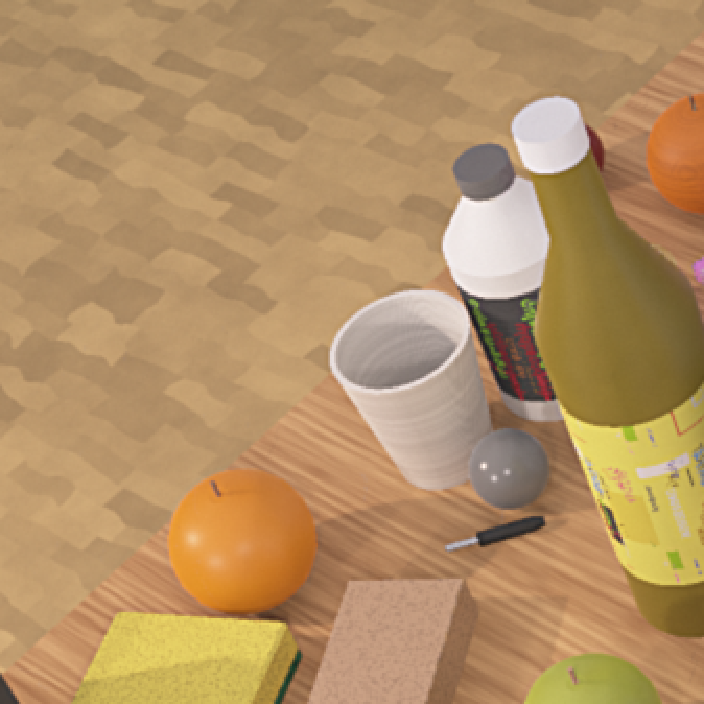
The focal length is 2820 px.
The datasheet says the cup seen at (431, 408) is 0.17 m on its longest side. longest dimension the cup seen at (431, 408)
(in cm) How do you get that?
True size: about 17.0 cm (from the question)
So the length is 17.0 cm.
